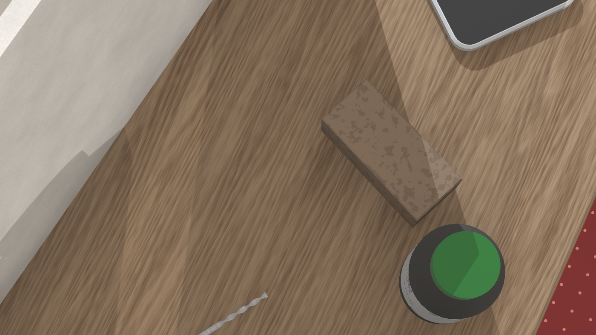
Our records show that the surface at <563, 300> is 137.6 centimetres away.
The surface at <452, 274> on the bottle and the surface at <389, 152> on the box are 10.9 centimetres apart.
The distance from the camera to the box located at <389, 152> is 63.4 centimetres.
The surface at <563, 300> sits 137.6 centimetres from the camera.
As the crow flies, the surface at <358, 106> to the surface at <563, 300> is 80.5 centimetres.
